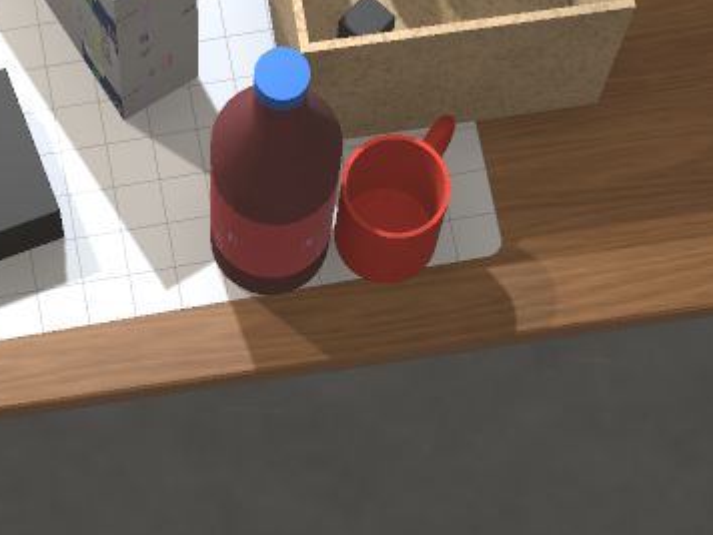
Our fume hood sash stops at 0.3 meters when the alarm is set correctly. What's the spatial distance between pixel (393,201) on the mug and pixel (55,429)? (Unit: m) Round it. about 0.7 meters
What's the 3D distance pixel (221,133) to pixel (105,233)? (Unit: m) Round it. about 0.2 meters
